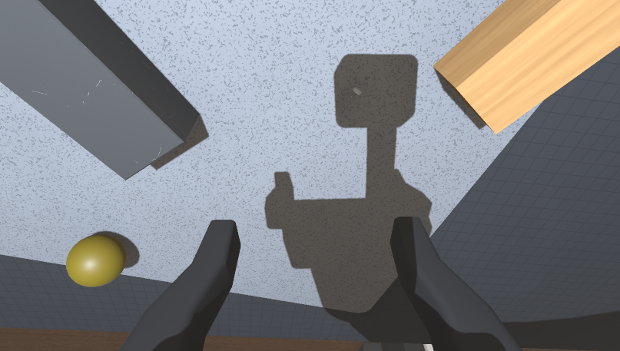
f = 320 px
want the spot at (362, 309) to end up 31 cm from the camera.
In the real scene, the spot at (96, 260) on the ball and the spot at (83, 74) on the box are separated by 15.6 cm, point to point.
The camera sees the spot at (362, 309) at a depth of 36.1 cm.
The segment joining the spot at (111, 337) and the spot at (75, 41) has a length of 205.9 cm.
